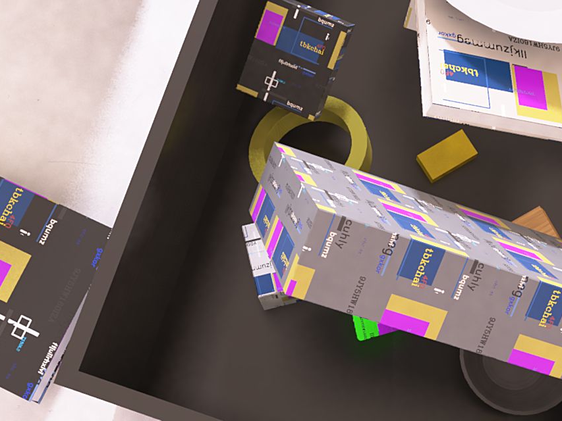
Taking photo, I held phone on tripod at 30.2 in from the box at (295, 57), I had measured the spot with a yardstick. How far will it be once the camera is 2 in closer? That would be 28.2 in.
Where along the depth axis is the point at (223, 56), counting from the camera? 29.7 in.
